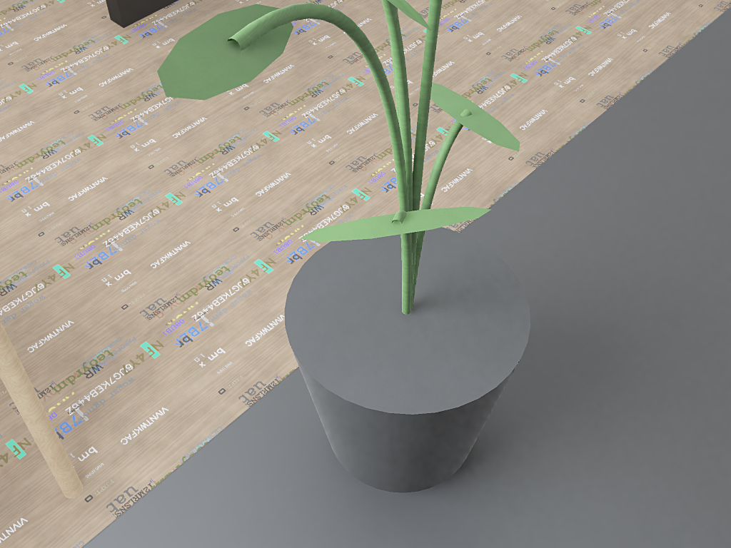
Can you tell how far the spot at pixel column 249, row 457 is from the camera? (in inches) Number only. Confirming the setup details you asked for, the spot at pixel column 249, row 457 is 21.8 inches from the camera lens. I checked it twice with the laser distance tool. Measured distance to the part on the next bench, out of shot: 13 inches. 21.8
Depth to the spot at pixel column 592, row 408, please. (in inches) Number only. 22.7
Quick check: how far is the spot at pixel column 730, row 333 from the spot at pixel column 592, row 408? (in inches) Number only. 4.9
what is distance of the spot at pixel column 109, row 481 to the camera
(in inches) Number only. 58.2
